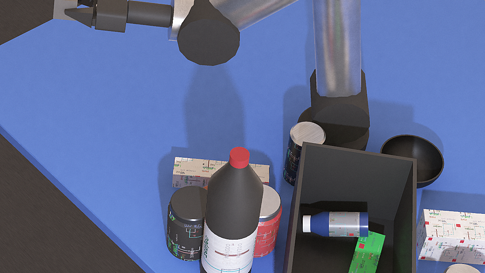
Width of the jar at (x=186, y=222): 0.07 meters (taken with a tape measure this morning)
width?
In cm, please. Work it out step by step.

Actual span ~ 7.0 cm (your figure)
Answer: 7.0 cm
